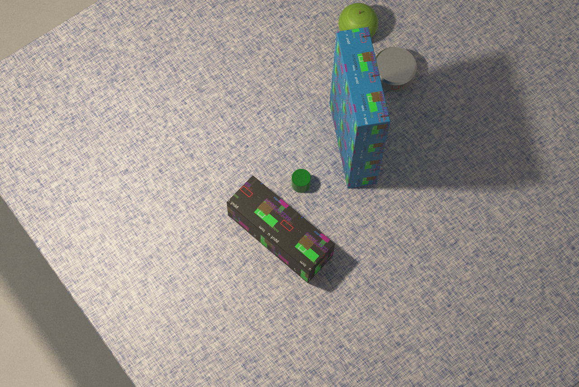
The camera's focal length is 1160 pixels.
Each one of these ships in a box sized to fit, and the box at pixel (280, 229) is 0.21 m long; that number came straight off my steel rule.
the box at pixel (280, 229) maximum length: 0.21 m
